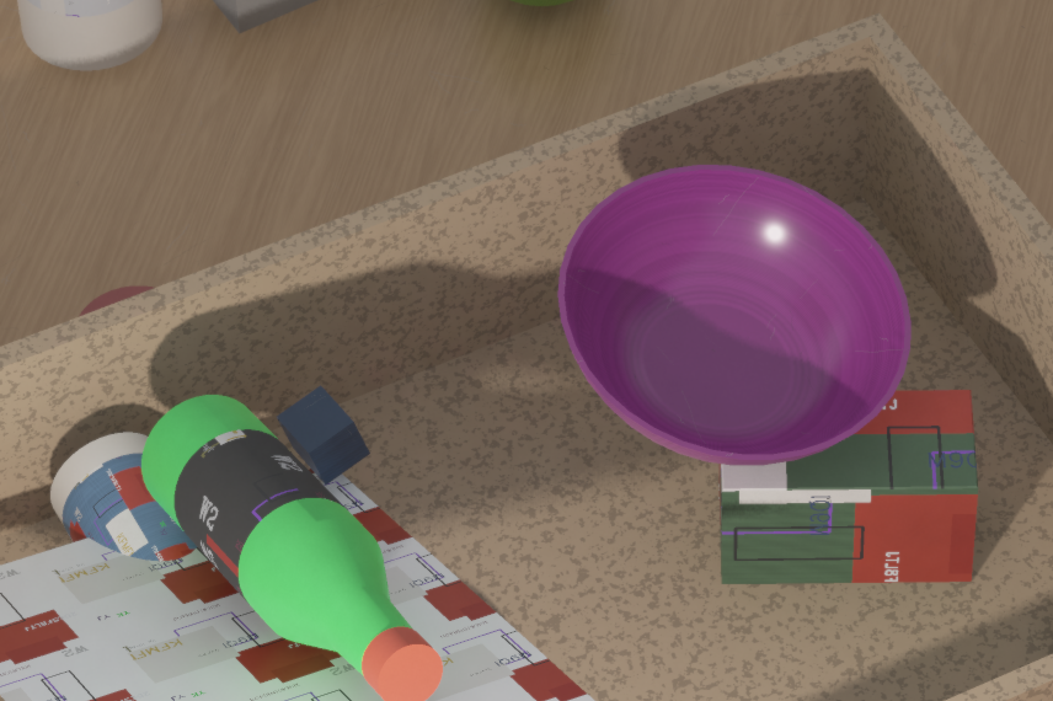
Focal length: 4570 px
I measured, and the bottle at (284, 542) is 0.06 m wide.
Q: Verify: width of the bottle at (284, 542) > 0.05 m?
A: Yep
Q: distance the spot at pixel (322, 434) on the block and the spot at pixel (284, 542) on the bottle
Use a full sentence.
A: The straight-line distance between the spot at pixel (322, 434) on the block and the spot at pixel (284, 542) on the bottle is 0.17 m.
